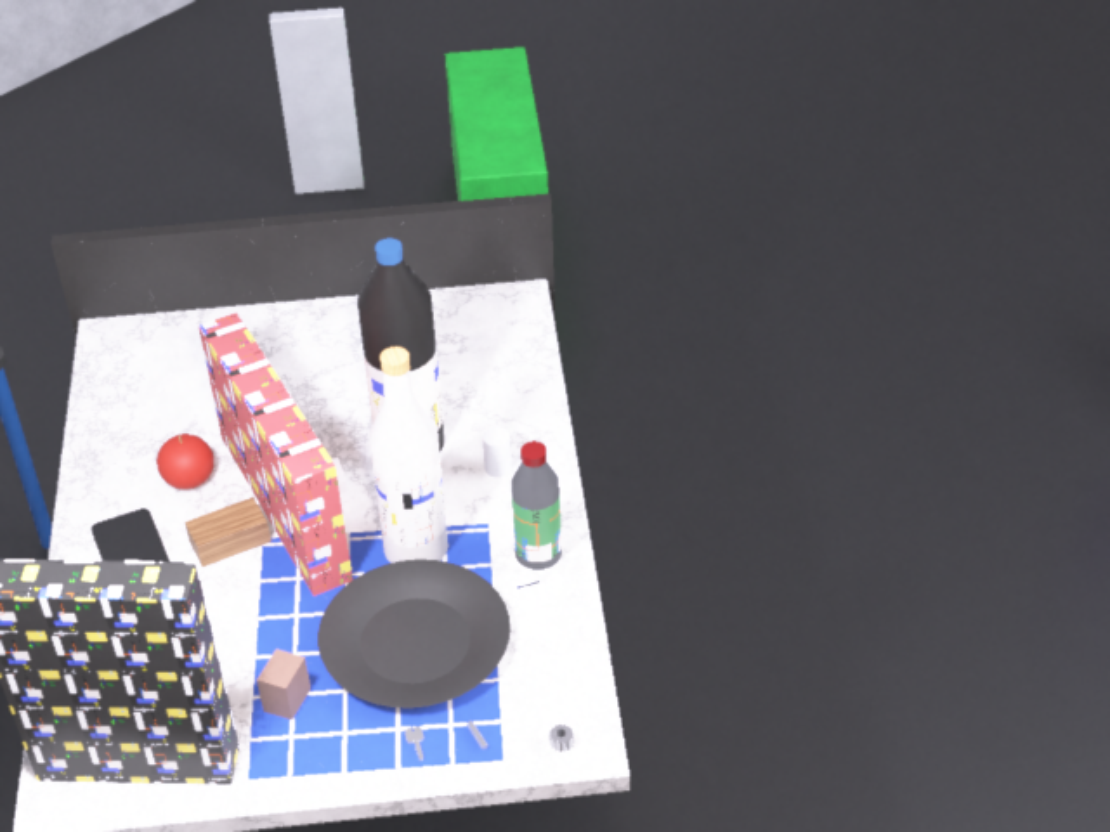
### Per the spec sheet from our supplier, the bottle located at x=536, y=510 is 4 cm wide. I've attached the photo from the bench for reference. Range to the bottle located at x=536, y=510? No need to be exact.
150 cm

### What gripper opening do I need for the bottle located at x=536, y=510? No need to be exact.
4 cm

